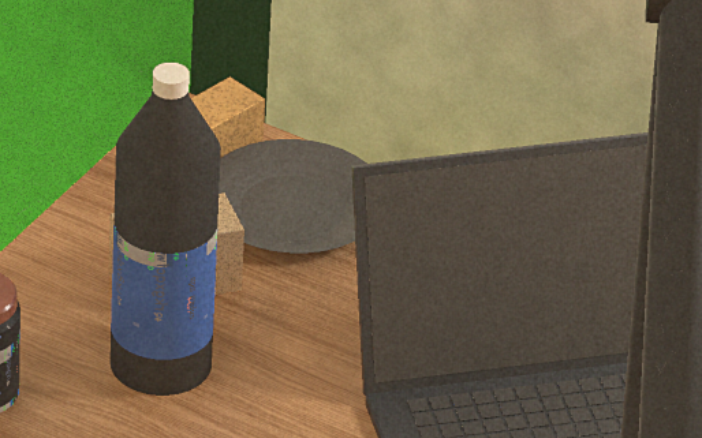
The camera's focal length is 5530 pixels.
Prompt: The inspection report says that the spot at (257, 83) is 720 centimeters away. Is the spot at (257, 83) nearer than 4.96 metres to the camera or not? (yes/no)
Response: No.

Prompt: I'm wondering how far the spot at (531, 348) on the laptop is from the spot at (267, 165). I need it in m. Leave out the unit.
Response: 0.41

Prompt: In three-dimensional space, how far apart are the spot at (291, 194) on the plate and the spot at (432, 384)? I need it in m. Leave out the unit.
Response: 0.34

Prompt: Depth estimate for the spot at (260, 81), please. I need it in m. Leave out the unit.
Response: 7.19

